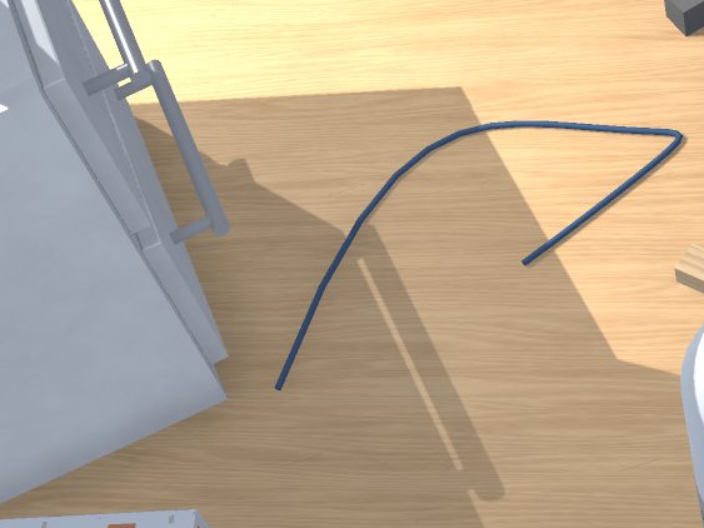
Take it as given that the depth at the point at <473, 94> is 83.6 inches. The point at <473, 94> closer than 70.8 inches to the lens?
No.
